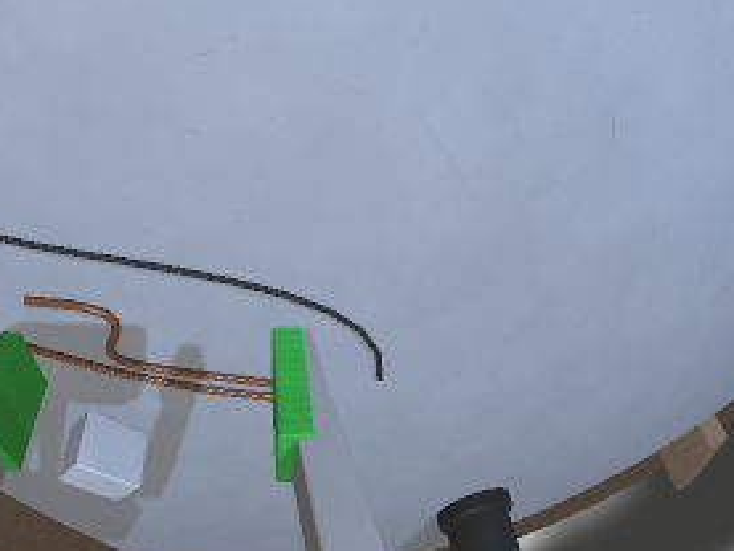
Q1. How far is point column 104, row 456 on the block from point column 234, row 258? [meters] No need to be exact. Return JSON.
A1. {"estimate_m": 0.16}

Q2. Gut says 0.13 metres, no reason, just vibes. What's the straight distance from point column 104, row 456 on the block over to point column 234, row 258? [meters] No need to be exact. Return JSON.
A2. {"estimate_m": 0.16}

